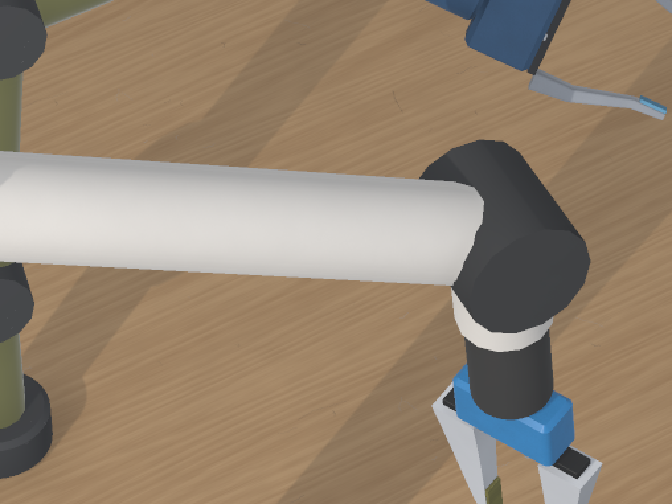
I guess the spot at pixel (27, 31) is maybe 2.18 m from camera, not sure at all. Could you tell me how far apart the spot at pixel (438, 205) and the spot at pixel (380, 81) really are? around 0.85 m
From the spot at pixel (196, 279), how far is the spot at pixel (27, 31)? around 0.44 m
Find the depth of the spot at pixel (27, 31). around 2.61 m
